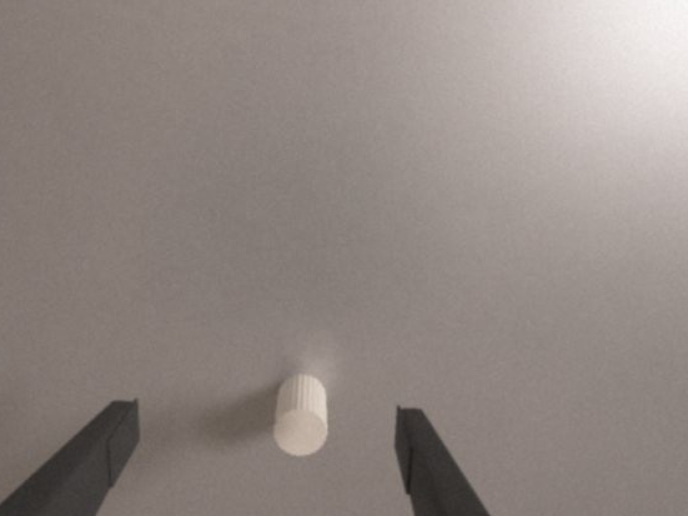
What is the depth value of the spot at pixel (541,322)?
Around 0.184 m

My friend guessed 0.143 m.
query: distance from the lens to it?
Around 0.184 m

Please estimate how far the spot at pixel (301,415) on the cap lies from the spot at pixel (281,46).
Around 0.11 m

